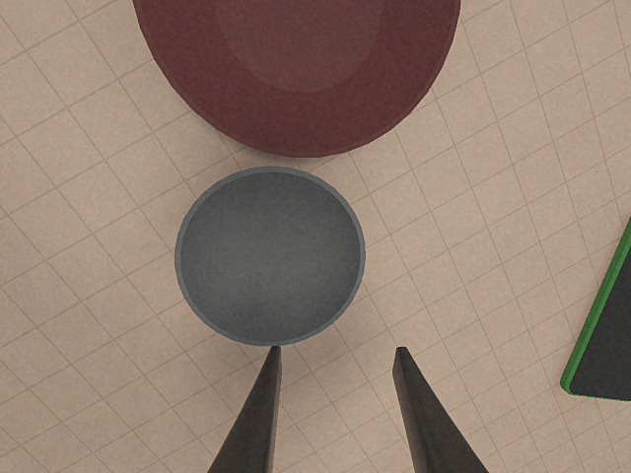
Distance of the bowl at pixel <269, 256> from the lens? 22.2 cm
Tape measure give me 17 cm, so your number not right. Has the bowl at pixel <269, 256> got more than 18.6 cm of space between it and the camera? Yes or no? no
